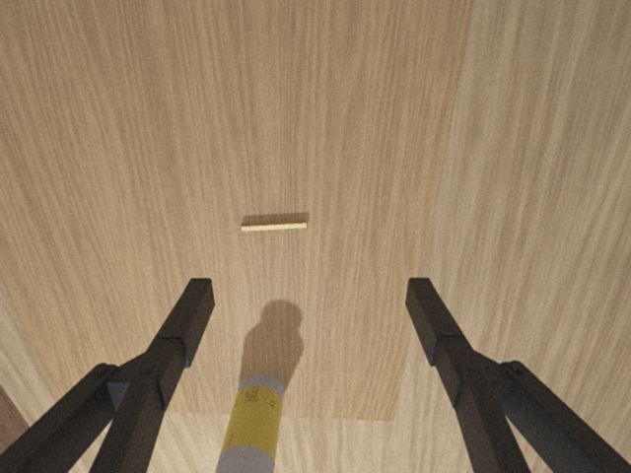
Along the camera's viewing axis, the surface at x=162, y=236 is 0.3 m out.
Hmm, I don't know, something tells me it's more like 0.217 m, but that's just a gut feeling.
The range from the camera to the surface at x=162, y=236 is 0.3 m.
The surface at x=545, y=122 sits 0.251 m from the camera.
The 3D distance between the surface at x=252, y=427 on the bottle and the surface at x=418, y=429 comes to 0.208 m.
